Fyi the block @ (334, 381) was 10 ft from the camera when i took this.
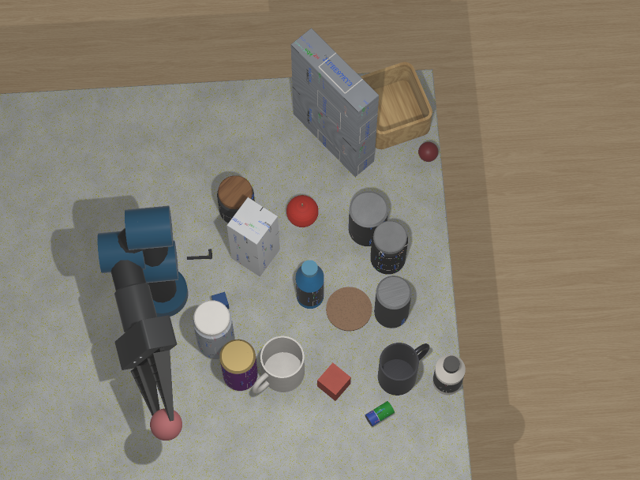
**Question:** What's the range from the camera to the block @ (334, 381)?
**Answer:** 10 ft

